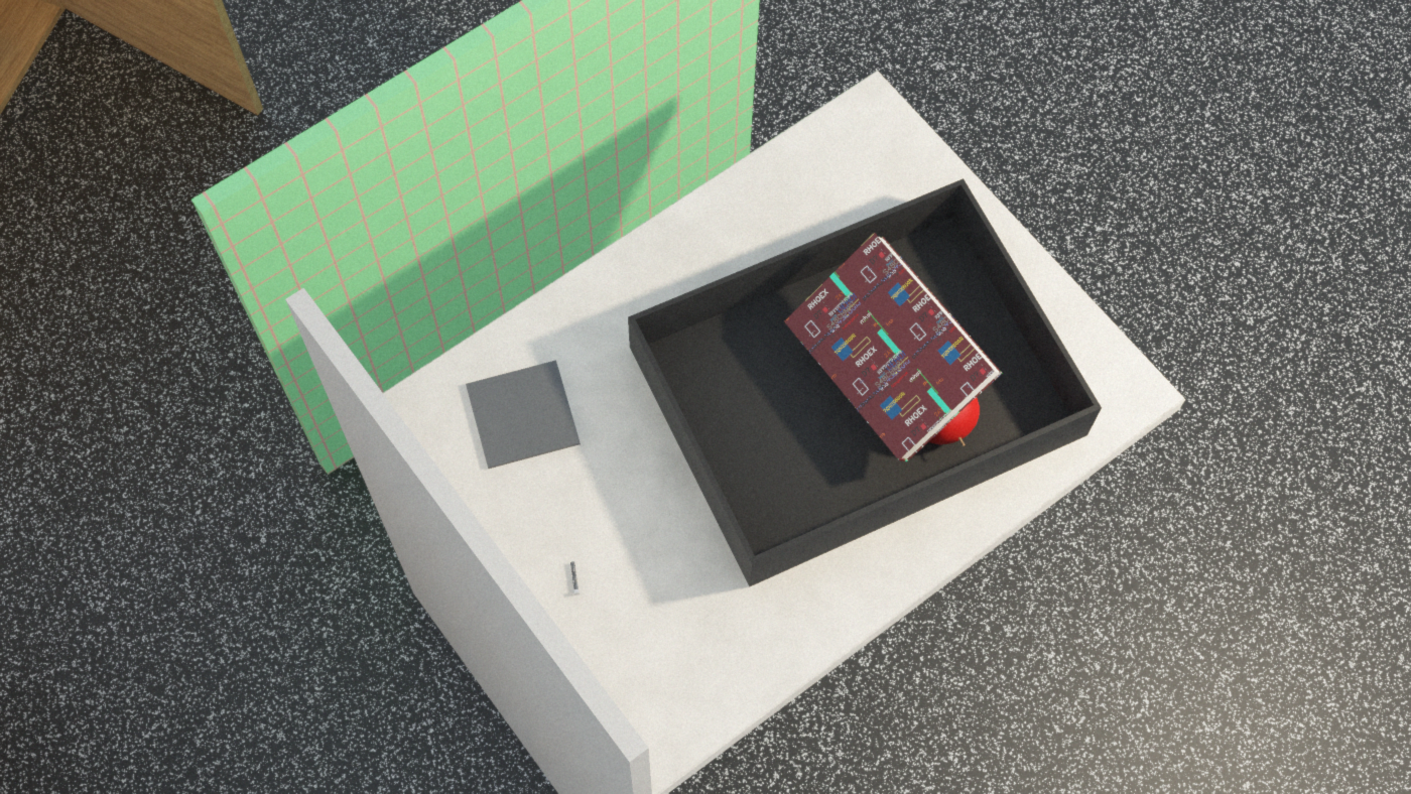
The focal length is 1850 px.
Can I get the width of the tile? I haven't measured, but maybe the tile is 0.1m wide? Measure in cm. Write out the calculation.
Depth ~ 196.9 cm
Edge pixels: (476, 426), (568, 401)
Size in pixels = sqrt((568 - 476)**2 + (426 - 401)**2) = 95 px
Real size = depth * size in pixels / focal length = 196.9 * 95 / 1850 = 10.1 cm
